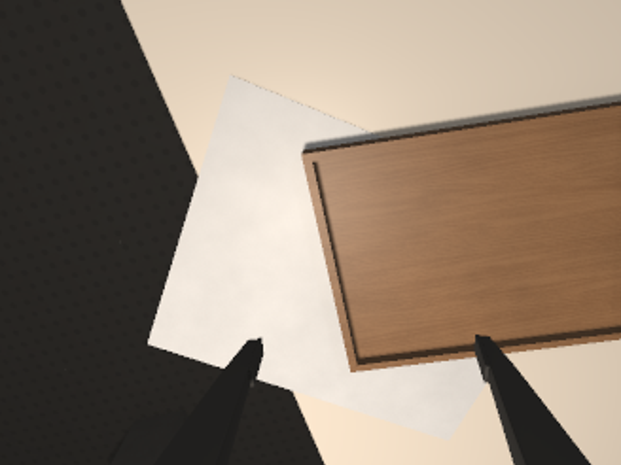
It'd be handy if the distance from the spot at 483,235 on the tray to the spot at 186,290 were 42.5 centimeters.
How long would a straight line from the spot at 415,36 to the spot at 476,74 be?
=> The direct distance between the spot at 415,36 and the spot at 476,74 works out to 5.5 centimeters.
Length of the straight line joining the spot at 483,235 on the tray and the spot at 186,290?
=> The Euclidean distance from the spot at 483,235 on the tray to the spot at 186,290 measures 27.5 centimeters.
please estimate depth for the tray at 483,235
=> The depth at the tray at 483,235 is 41.4 centimeters.
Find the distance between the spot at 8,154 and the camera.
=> The z-distance from the camera to the spot at 8,154 is 131.5 centimeters.
